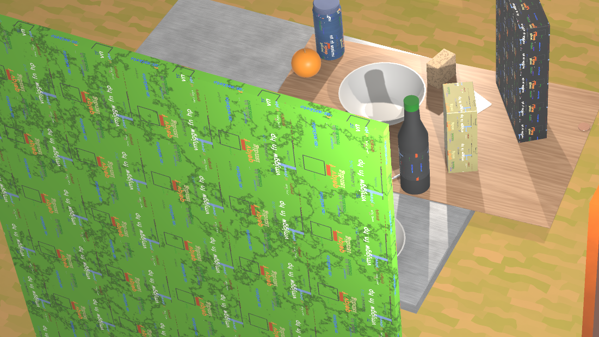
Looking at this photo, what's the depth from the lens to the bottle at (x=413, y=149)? 11ft
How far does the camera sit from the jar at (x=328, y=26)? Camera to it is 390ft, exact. I think there's been a mix-up: it looks like 12ft, not 390ft.
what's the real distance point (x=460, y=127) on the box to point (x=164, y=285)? 2ft
